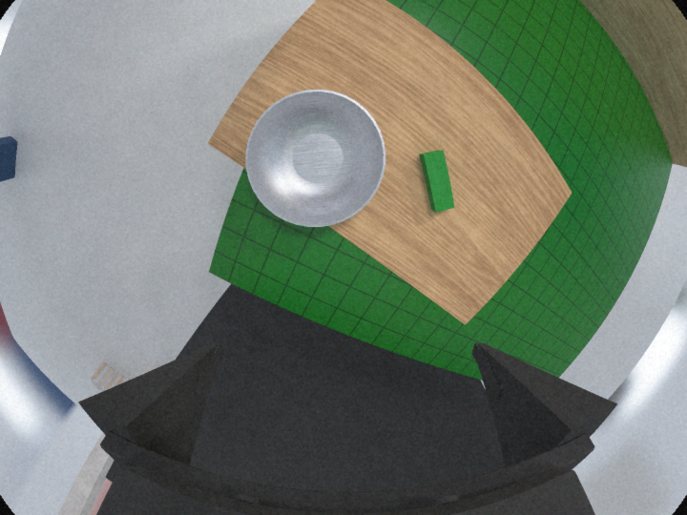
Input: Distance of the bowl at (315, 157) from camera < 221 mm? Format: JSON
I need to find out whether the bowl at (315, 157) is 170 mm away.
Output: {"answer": false}
